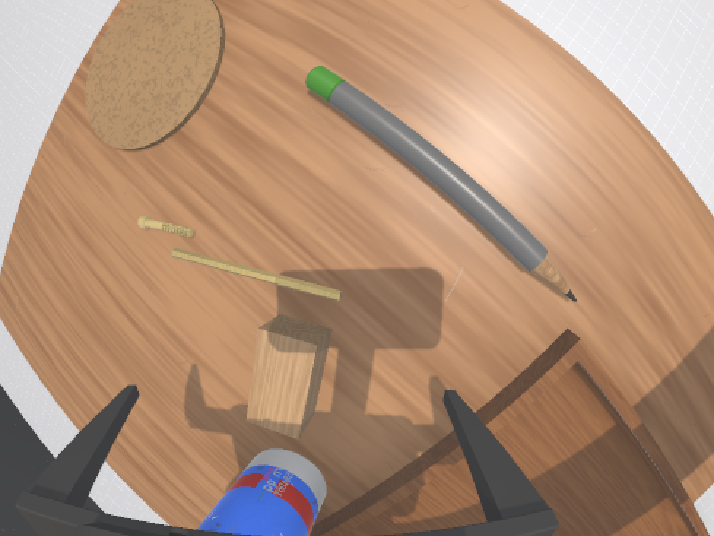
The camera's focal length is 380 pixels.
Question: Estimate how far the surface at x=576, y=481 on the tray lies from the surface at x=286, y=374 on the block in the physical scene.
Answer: 5.7 inches

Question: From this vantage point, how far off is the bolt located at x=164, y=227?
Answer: 6.4 inches

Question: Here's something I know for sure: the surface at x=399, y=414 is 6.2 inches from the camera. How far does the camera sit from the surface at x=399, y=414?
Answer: 6.2 inches

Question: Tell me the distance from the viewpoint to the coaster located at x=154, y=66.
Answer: 6.1 inches

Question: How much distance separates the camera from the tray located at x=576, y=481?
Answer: 5.6 inches

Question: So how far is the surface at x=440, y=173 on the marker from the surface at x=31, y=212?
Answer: 10 inches

